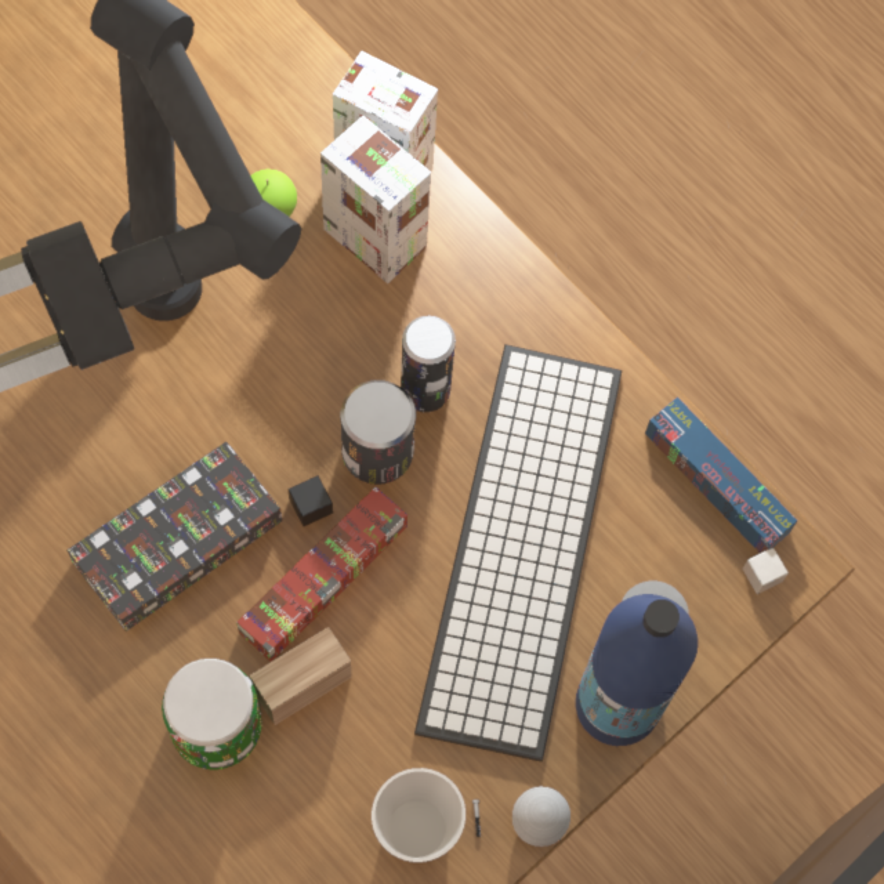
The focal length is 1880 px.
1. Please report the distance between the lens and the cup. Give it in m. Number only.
1.83
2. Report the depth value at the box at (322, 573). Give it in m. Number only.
1.87
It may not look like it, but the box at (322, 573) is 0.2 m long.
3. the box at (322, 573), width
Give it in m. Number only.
0.05
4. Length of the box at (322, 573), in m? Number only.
0.2
